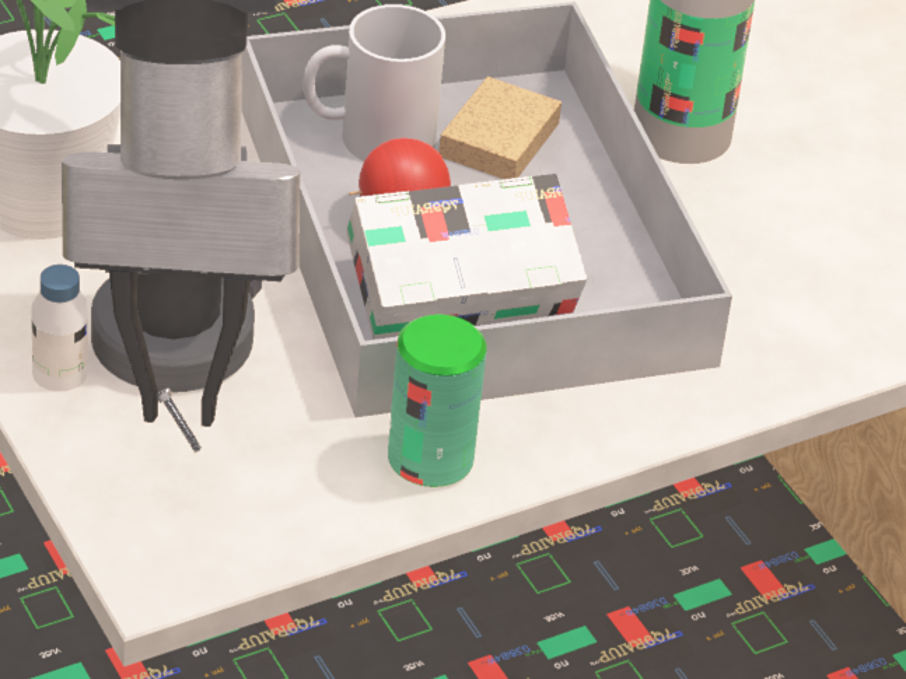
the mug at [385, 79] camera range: 2.5m
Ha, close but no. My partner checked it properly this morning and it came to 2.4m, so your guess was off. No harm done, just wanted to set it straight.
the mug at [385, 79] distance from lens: 2.4m
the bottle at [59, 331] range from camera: 2.2m
